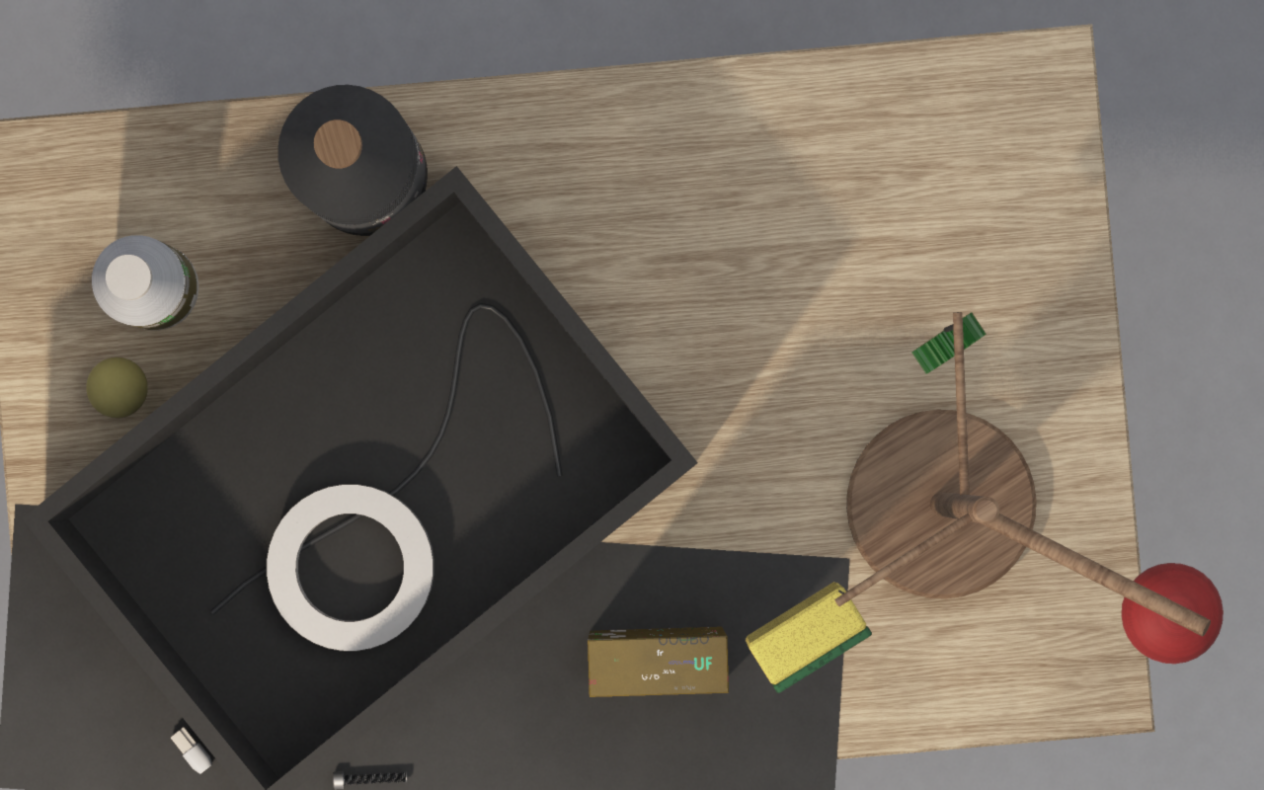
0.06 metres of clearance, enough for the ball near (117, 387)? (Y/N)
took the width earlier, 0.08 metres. N
